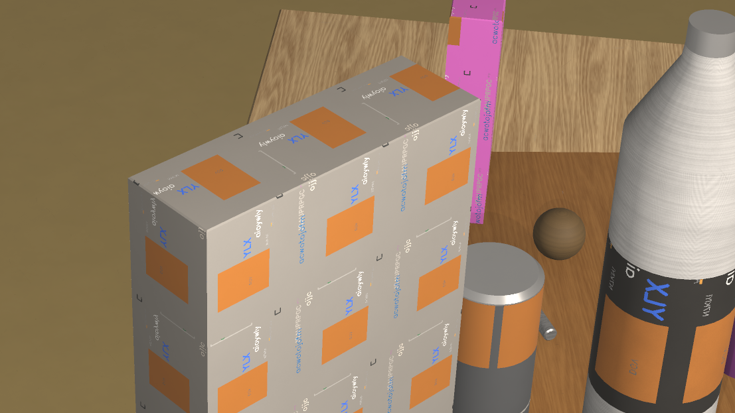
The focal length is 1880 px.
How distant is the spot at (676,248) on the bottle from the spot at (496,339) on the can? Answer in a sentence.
A straight line from the spot at (496,339) on the can to the spot at (676,248) on the bottle would be 134 millimeters long.
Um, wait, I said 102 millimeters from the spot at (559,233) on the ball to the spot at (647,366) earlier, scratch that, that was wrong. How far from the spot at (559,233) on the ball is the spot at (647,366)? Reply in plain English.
Straight-line distance, the spot at (559,233) on the ball to the spot at (647,366): 224 millimeters.
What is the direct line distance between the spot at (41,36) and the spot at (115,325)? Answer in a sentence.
The spot at (41,36) and the spot at (115,325) are 813 millimeters apart.
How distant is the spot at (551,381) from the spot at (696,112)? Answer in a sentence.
A string stretched from the spot at (696,112) to the spot at (551,381) would measure 278 millimeters.
